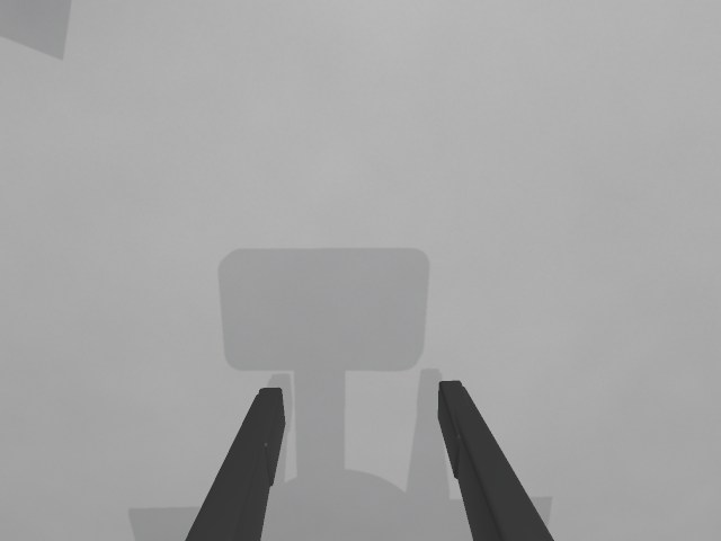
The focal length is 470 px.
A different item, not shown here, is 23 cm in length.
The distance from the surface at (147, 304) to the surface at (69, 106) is 5.7 cm.
